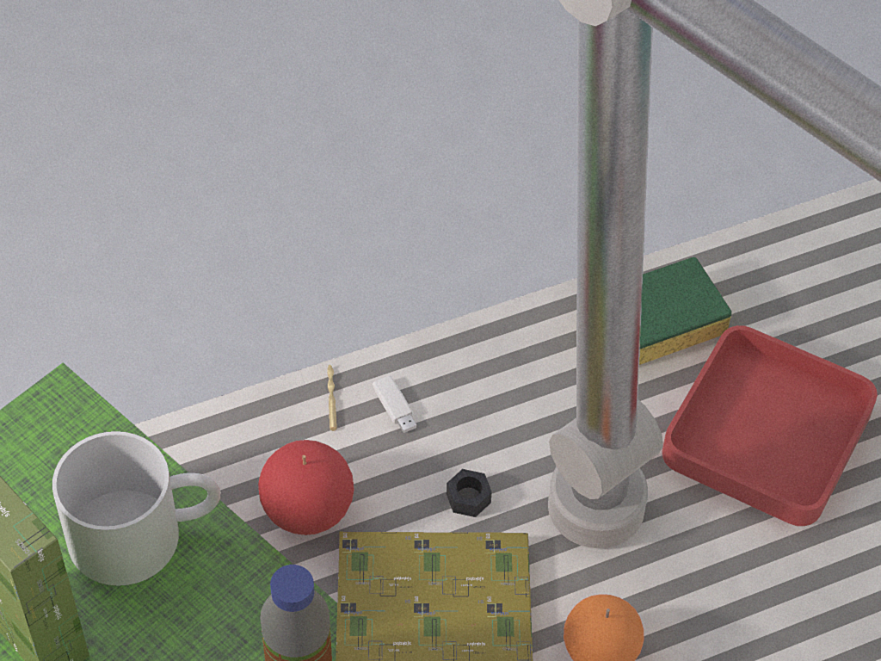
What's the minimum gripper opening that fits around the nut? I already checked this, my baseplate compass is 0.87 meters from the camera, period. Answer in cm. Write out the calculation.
Distance from the camera ≈ 155.9 cm
Endpoints: (446, 488), (490, 497)
Span in the image = sqrt((490 - 446)^2 + (497 - 488)^2) = 45 px
Focal length ≈ 1960 px
Real span = distance from the camera * span in the image / focal length = 155.9 * 45 / 1960 = 3.6 cm
